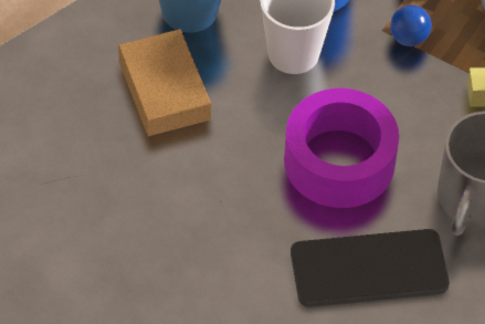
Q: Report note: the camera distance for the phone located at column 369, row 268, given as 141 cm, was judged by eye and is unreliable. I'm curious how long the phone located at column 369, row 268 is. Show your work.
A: Distance from the camera ≈ 203.7 cm
Edge pixels: (293, 274), (444, 260)
Span in pixels = sqrt((444 - 293)^2 + (274 - 260)^2) = 152 px
Focal length ≈ 2120 px
True span = distance from the camera * span in pixels / focal length = 203.7 * 152 / 2120 = 14.6 cm
